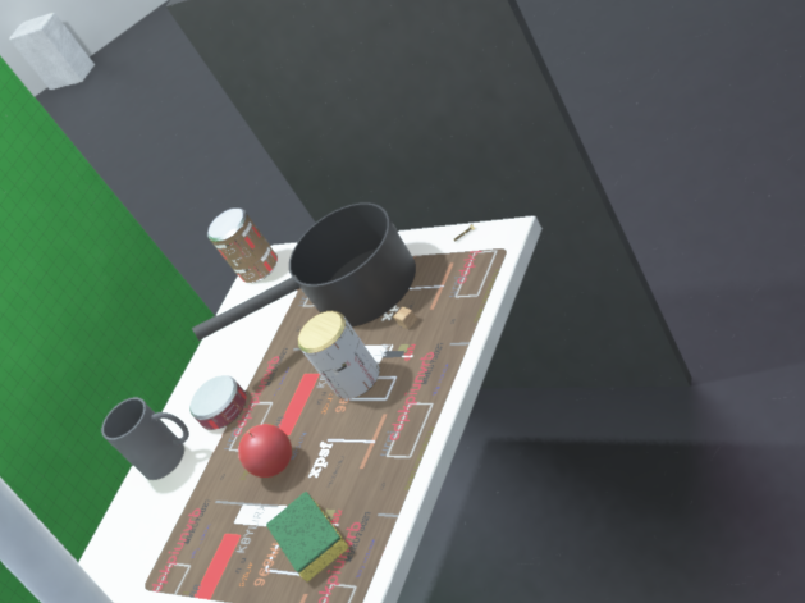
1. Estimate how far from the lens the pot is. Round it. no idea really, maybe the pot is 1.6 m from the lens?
1.8 m
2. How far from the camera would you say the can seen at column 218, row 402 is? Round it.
1.7 m
